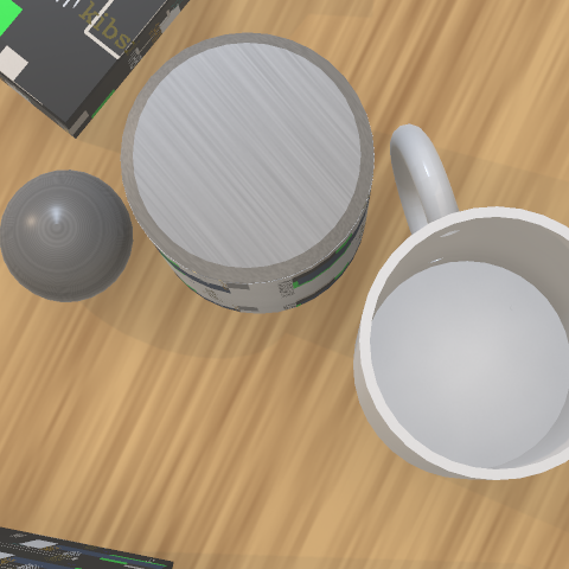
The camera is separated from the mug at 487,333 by 63.7 centimetres.
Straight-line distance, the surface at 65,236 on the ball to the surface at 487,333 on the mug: 14.8 centimetres.
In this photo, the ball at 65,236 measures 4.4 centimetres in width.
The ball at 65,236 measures 4.4 centimetres across.
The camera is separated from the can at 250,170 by 54.1 centimetres.
